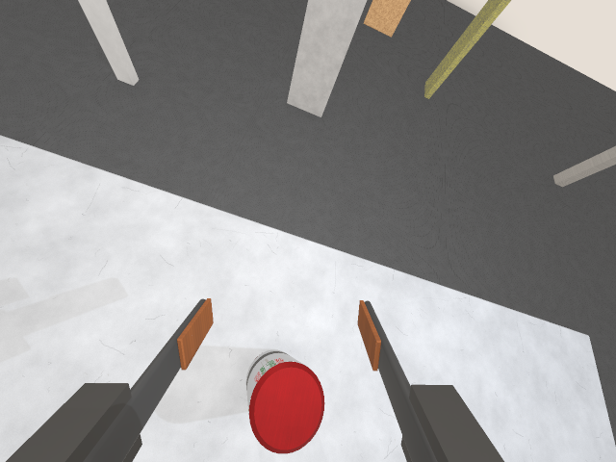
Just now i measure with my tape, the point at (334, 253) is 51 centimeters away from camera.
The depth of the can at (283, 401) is 26 centimeters.
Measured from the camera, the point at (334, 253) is 51 centimeters away.
